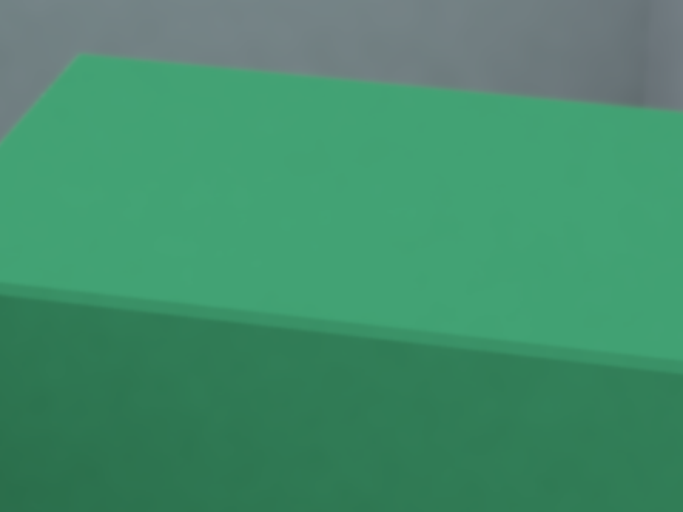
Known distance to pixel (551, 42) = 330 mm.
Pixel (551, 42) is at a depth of 330 mm.
